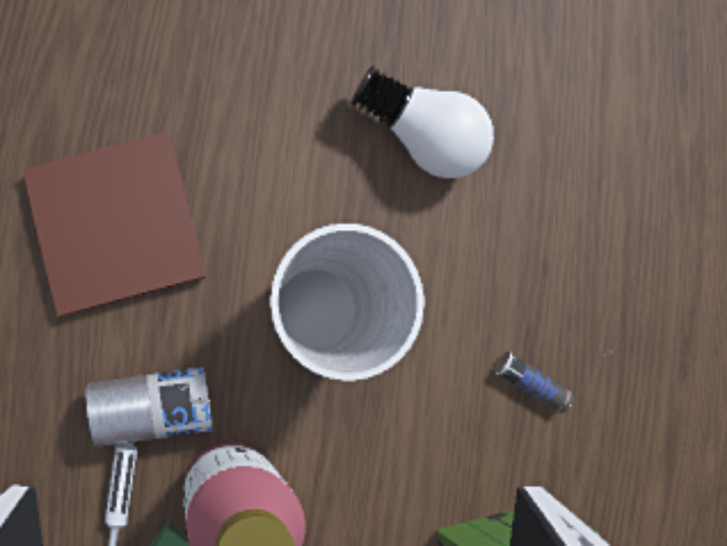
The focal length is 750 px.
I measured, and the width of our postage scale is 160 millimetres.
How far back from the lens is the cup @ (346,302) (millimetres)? 412
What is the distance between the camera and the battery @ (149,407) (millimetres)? 354
